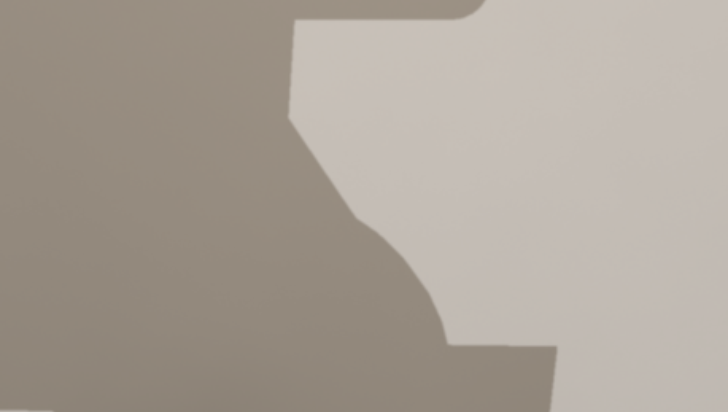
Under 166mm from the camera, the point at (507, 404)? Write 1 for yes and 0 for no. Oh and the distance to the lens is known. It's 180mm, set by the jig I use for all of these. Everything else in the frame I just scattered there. 0
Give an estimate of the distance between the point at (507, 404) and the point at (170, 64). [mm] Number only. 120
